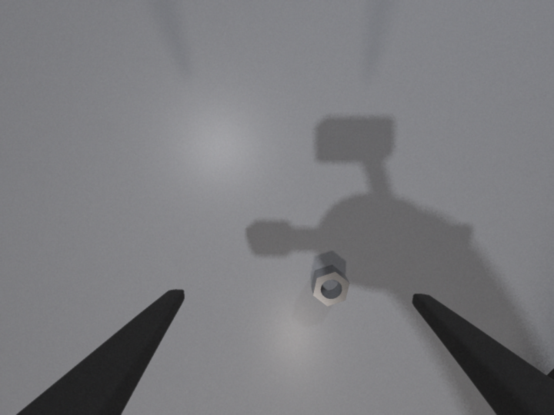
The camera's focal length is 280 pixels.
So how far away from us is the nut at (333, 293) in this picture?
approximately 22.1 cm
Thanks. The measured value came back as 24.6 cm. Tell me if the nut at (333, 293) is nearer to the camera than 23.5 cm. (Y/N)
N
